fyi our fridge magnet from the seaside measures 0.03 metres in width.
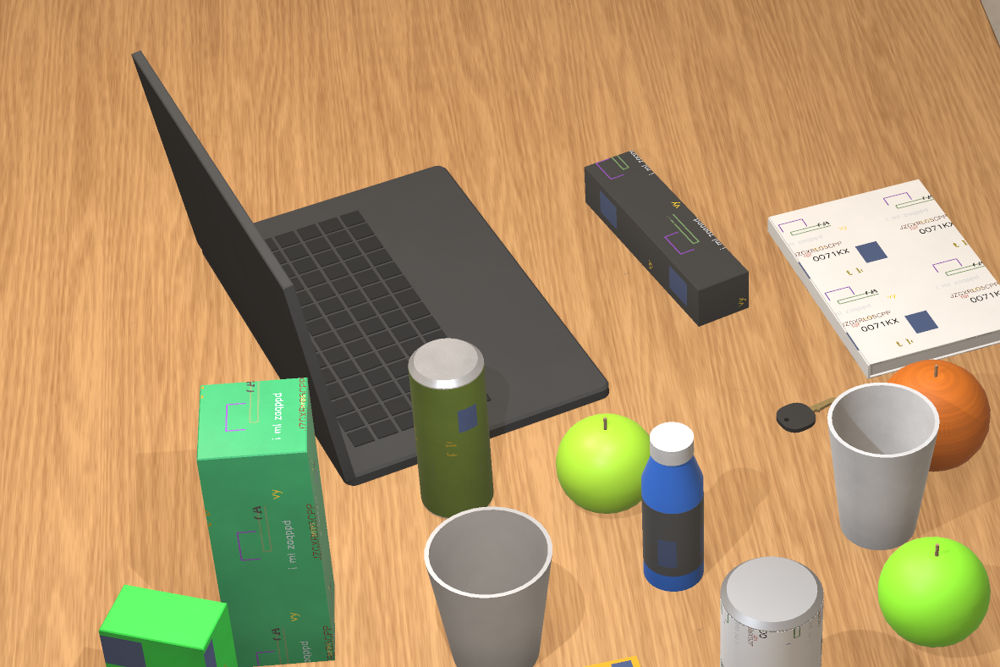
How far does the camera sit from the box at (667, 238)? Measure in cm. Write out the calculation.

True size ≈ 5.7 cm
Opposite edges: (639, 261), (692, 213)
Size in pixels = √((692 - 639)² + (261 - 213)²) = 72 px
Focal length ≈ 2710 px
Depth = focal length · true size / size in pixels = 2710 · 5.7 / 72 = 214.5 cm
